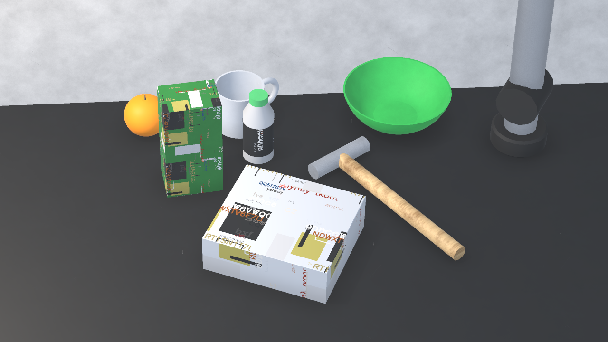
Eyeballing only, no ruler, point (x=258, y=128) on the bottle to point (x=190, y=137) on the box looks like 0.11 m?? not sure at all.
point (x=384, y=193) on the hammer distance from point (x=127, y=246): 0.41 m
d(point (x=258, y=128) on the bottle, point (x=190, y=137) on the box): 0.13 m
